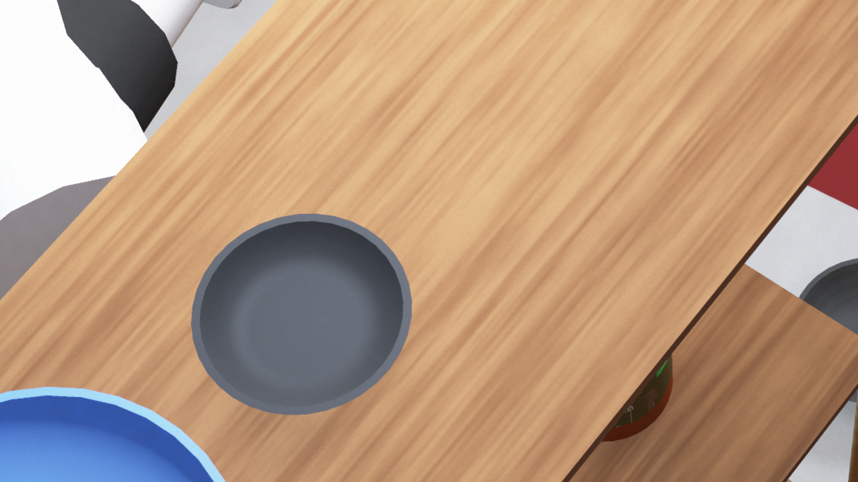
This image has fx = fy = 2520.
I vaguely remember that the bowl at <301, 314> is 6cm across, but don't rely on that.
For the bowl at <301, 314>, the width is 8cm.
